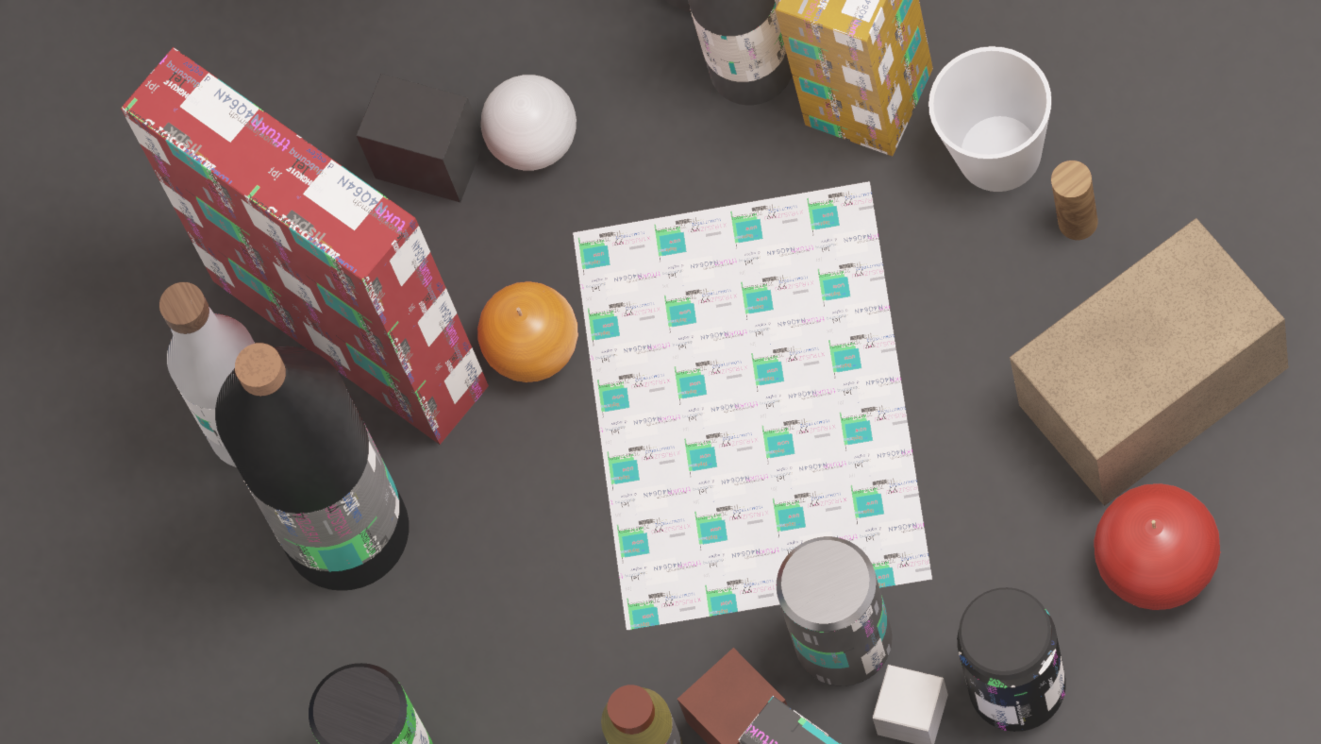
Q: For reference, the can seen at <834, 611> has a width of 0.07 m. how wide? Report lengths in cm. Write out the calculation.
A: Real size = 7.0 cm (as stated)
No estimate is needed, so the answer is 7.0 cm.
